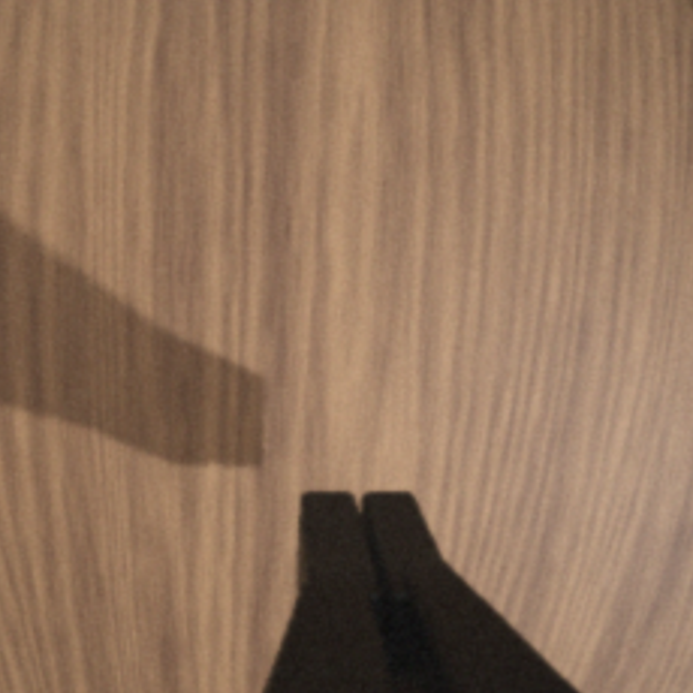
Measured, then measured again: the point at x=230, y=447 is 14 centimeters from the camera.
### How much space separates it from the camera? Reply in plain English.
According to the information above, 14 centimeters.

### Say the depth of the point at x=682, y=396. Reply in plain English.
15 centimeters.

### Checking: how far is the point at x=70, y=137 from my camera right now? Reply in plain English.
The camera is 12.2 centimeters from the point at x=70, y=137.

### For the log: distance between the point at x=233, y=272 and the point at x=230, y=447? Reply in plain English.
Straight line: 4.1 centimeters.

